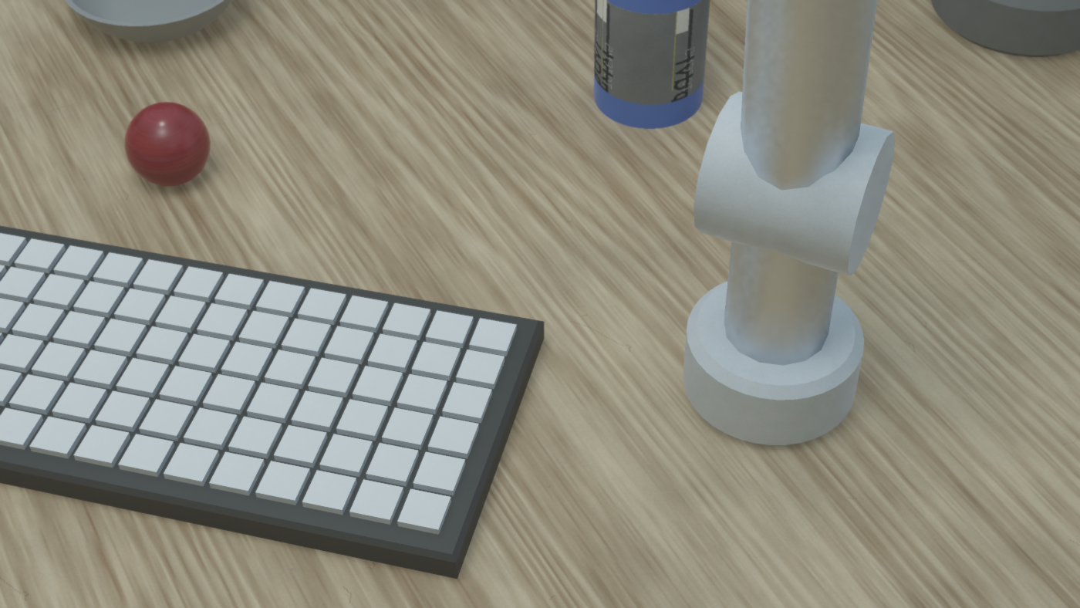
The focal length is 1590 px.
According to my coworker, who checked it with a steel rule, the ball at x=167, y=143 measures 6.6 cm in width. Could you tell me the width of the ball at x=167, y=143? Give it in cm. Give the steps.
Actual span = 6.6 cm, as given
Answer: 6.6 cm
